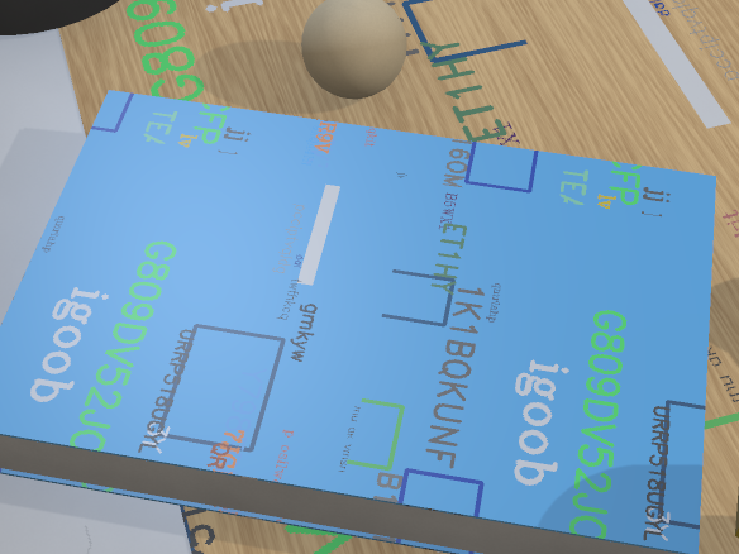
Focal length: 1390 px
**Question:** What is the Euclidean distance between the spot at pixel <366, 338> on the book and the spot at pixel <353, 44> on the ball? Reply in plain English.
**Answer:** Around 5.4 inches.

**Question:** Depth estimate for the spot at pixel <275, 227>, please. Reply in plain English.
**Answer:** The camera is 19.5 inches from the spot at pixel <275, 227>.

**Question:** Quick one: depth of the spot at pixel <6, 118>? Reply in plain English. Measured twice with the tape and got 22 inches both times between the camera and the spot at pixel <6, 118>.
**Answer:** The depth is 22 inches.

